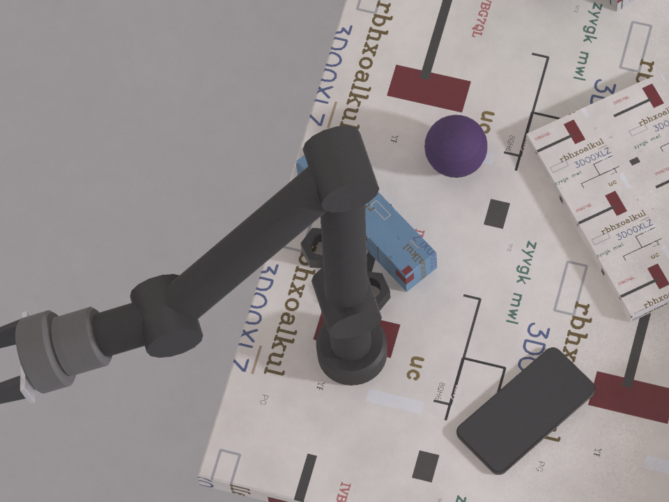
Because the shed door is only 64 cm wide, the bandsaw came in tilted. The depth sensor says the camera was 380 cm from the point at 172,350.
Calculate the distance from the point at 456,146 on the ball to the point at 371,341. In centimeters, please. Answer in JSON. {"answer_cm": 28}
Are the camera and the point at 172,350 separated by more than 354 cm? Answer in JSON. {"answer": true}
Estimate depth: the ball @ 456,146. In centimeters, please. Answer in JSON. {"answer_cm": 420}
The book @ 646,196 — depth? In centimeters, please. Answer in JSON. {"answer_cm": 422}
